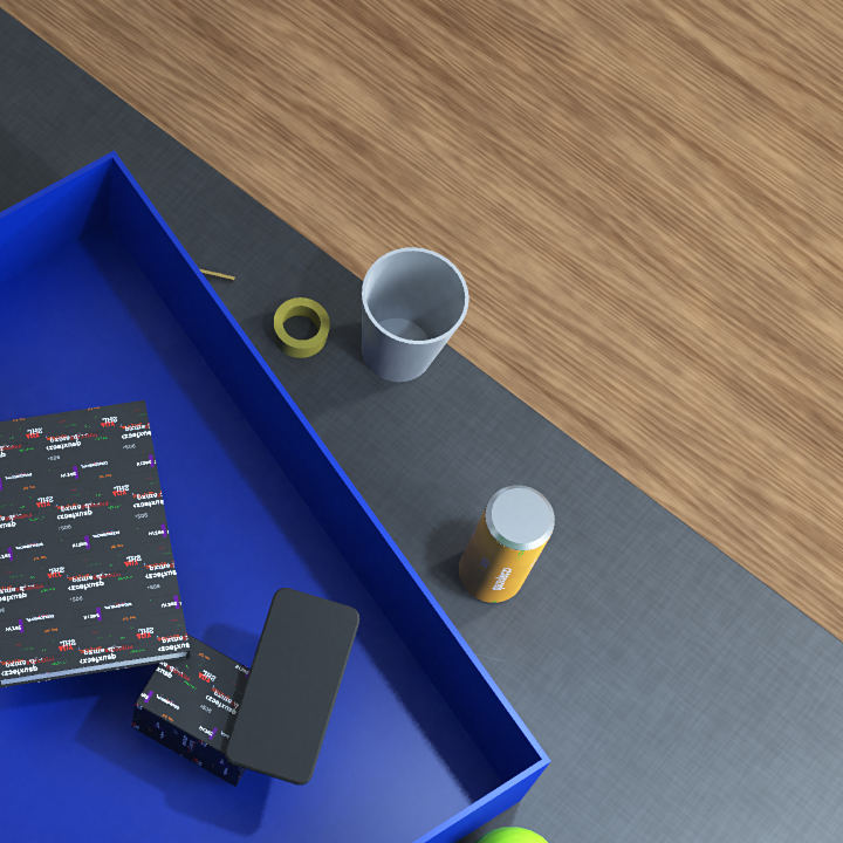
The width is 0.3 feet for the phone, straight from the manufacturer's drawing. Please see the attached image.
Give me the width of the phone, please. The phone measures 0.3 feet across.
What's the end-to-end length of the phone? The longest visible dimension of the phone is 0.6 feet.
